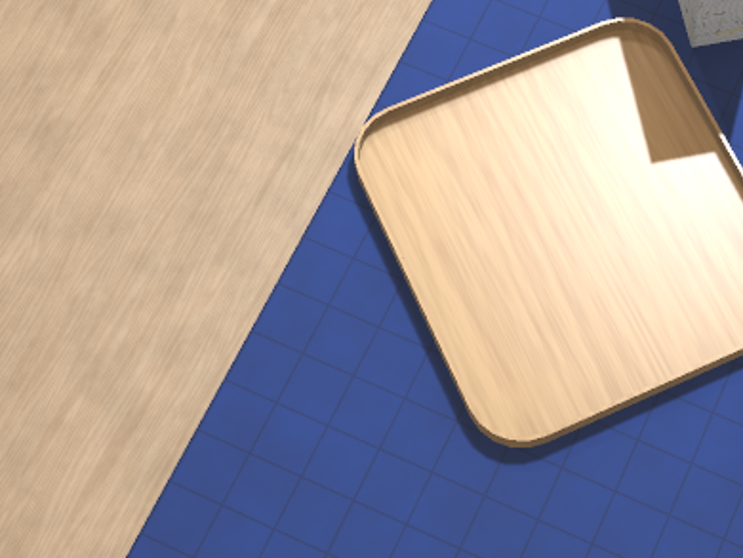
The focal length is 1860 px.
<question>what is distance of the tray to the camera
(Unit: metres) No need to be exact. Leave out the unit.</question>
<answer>1.6</answer>
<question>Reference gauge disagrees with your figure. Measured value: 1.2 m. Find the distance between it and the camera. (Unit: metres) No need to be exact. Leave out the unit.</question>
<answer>1.2</answer>
